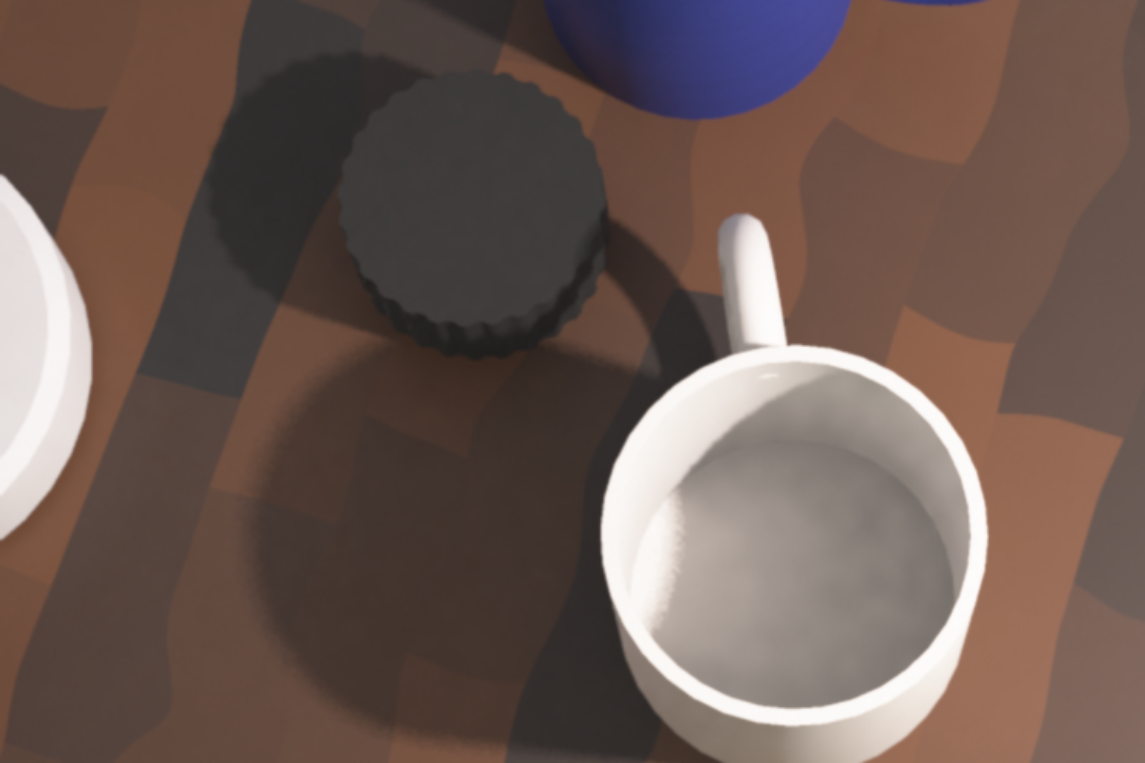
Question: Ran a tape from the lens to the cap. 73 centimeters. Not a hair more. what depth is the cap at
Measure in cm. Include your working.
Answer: Depth = 73.0 cm (given)
No estimate is needed, so the answer is 73.0 cm.
